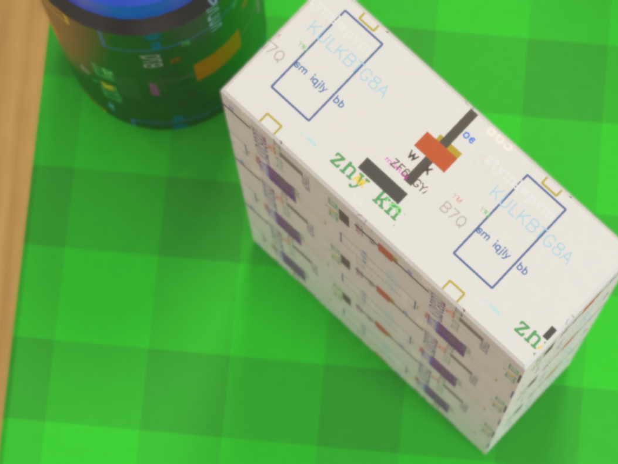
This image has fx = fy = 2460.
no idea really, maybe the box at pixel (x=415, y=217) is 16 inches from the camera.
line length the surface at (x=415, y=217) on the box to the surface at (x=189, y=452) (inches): 8
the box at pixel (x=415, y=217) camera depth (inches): 21
